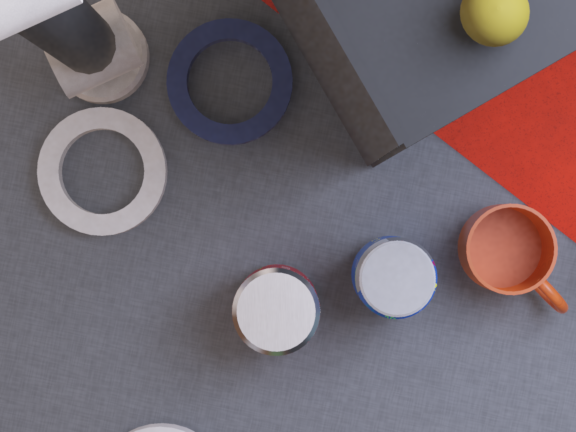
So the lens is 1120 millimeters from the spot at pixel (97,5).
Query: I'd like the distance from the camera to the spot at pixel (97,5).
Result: 1120 millimeters.
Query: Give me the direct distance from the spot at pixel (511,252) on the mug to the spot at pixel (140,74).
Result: 275 millimeters.
